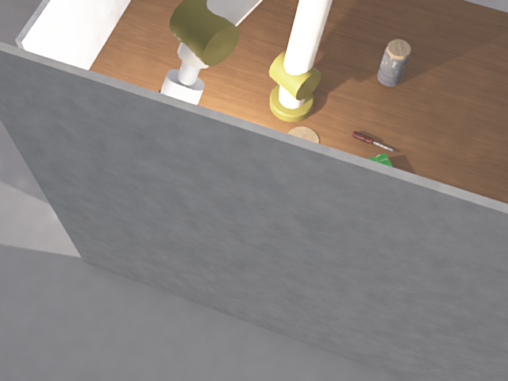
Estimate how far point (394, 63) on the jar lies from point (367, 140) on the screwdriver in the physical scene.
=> approximately 0.24 m
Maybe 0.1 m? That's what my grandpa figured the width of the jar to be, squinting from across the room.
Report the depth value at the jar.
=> approximately 1.9 m
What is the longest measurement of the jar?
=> approximately 0.15 m
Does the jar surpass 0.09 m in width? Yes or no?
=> no
